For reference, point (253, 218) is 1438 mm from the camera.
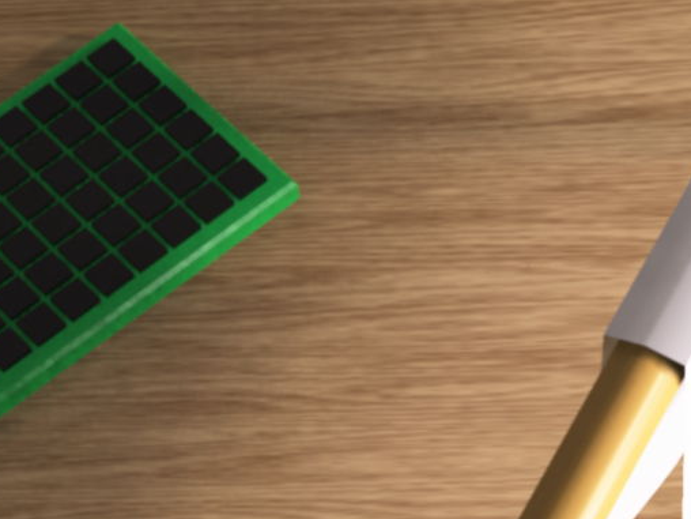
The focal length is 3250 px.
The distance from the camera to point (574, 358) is 1396 mm.
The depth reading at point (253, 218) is 1438 mm.
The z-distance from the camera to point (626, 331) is 1051 mm.
